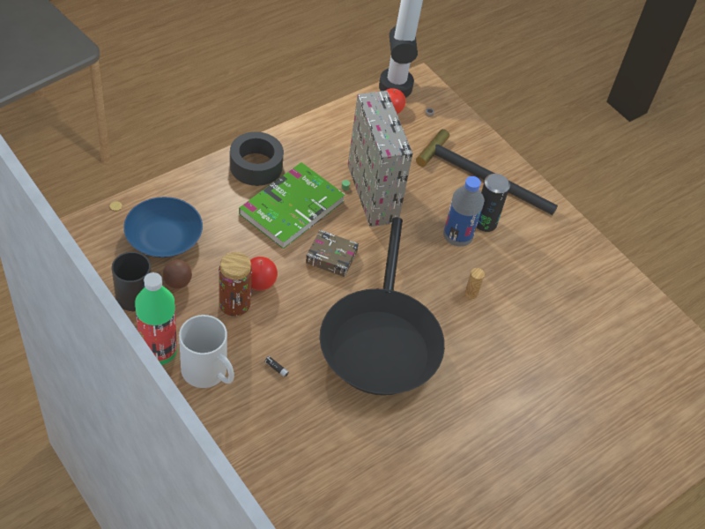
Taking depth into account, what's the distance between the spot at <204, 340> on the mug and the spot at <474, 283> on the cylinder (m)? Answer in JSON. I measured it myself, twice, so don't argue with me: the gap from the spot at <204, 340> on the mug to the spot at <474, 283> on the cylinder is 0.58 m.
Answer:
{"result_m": 0.58}
